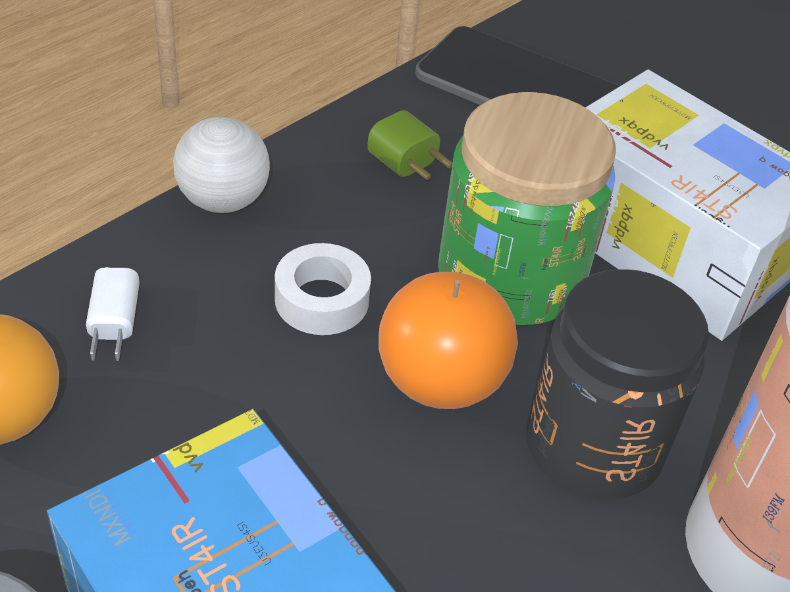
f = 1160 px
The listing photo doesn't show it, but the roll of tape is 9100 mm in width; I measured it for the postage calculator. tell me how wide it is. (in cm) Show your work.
9100 mm can't be right, so I'll go by the picture.
Distance from the camera: about 64.0 cm
Opposite edges: (274, 289), (369, 289)
Span in pixels = 369 - 274 = 95 px
True span = distance from the camera * span in pixels / focal length = 64.0 * 95 / 1160 = 5.2 cm
